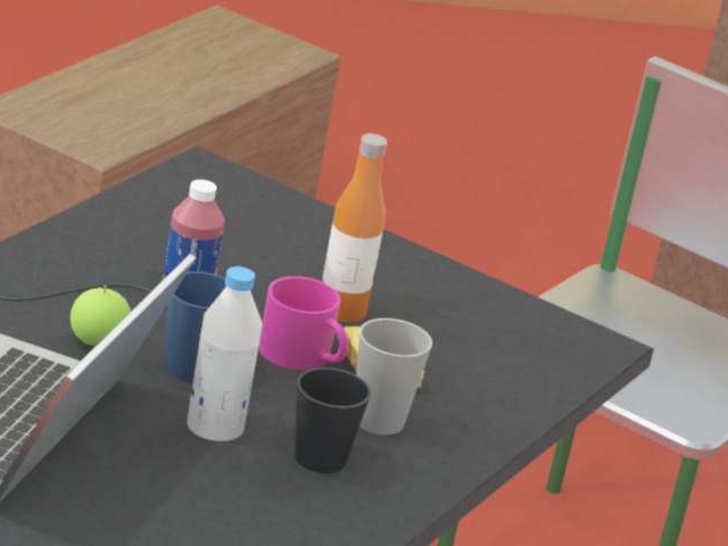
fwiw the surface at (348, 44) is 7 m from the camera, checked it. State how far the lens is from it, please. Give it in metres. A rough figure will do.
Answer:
7
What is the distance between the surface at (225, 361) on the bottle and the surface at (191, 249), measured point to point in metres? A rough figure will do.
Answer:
0.4
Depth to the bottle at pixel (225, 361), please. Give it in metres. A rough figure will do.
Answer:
3.1
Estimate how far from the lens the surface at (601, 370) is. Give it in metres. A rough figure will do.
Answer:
3.4
